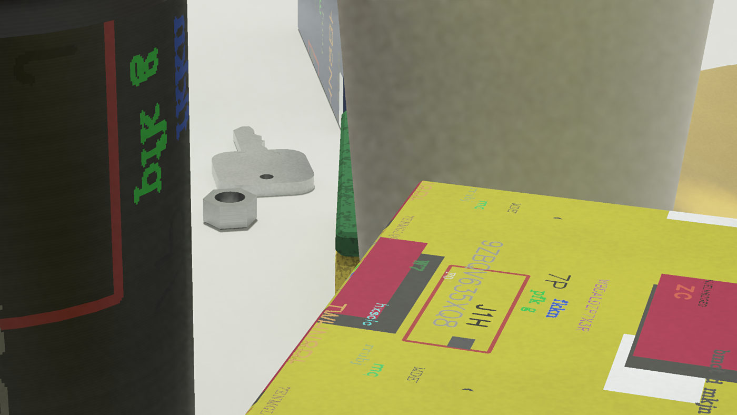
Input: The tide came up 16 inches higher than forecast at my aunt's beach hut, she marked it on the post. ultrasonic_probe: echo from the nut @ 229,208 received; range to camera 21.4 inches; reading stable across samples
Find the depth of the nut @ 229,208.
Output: 21.4 inches
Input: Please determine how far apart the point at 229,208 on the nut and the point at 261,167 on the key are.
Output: About 1.7 inches
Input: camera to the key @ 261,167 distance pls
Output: About 23 inches
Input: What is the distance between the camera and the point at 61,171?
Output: About 12.3 inches
